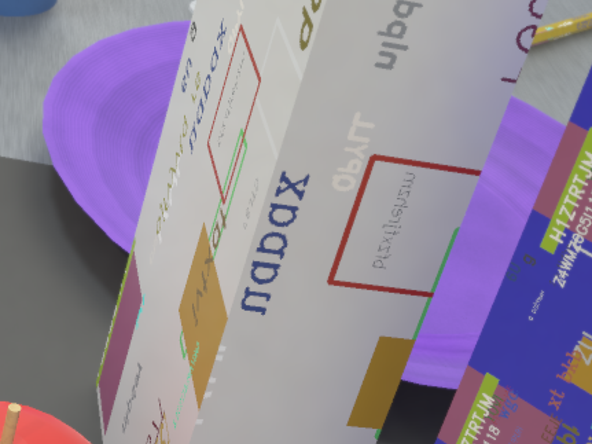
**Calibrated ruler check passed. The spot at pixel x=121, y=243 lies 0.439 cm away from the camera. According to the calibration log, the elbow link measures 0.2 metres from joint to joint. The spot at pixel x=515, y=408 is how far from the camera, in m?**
0.271 metres

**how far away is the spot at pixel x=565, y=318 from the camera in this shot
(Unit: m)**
0.259 metres

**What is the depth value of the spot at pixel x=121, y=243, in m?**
That 0.439 cm doesn't fit this picture. I'd estimate 0.439 metres.

